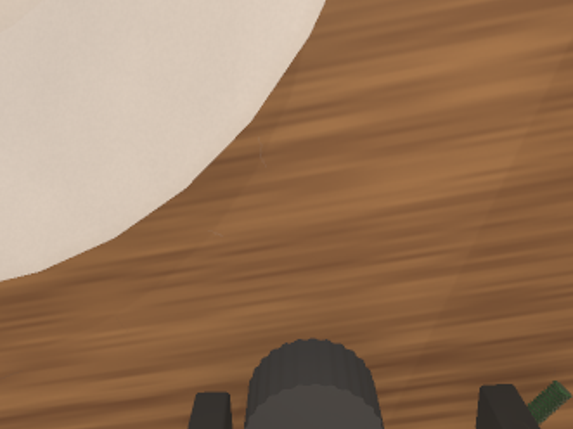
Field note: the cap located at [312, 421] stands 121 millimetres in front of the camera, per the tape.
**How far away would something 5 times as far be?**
605 millimetres.

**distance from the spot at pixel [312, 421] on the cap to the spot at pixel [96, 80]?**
Around 76 millimetres.

